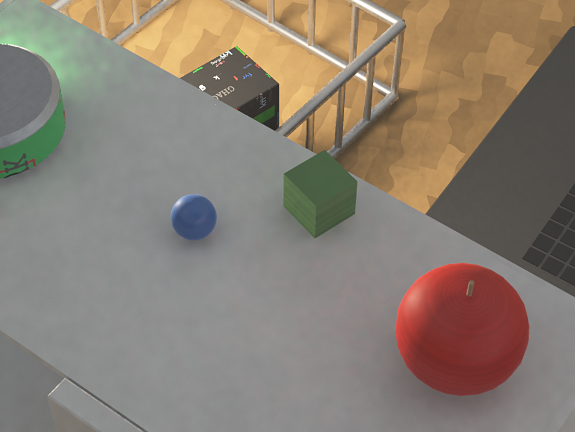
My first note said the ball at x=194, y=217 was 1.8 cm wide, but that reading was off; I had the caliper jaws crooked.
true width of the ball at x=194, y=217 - 2.5 cm
